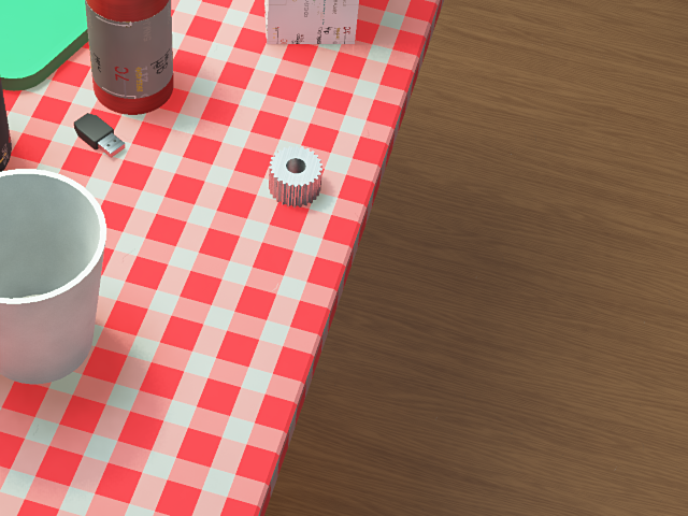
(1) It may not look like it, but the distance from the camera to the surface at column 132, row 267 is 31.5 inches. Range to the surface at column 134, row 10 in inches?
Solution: about 31.4 inches
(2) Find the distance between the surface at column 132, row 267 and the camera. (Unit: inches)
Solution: 31.5 inches
